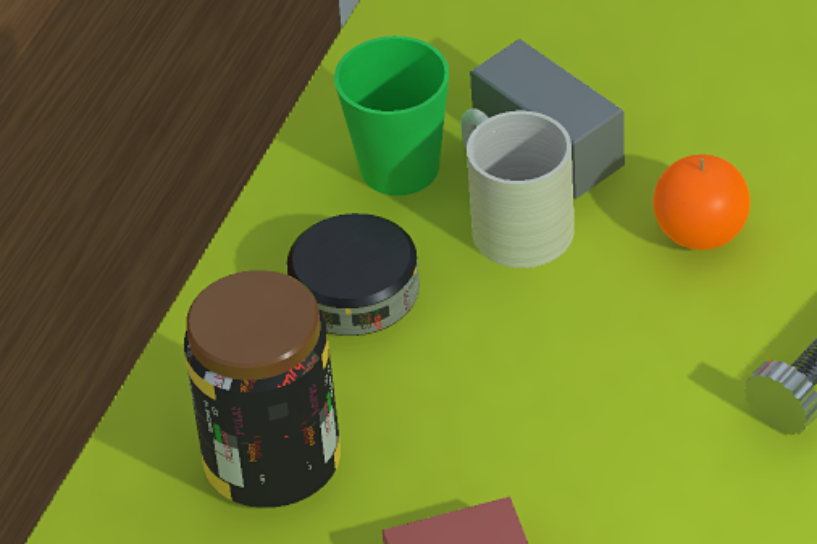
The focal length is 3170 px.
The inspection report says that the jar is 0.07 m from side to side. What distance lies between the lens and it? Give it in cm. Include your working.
True size = 7.0 cm, as given
Edge pixels: (192, 400), (331, 377)
Apparent size = sqrt((331 - 192)^2 + (400 - 377)^2) = 141 px
Distance from the camera = focal length * true size / apparent size = 3170 * 7.0 / 141 = 157.4 cm
